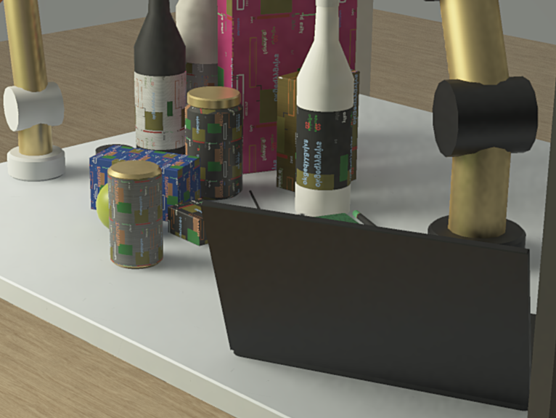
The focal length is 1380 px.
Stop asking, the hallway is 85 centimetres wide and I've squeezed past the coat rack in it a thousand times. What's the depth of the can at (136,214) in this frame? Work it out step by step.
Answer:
Real span: about 13.3 cm
Edge pixels: (134, 160), (137, 268)
Apparent span = sqrt((137 - 134)^2 + (268 - 160)^2) = 108 px
Distance = focal length * real span / apparent span = 1380 * 13.3 / 108 = 169.9 cm
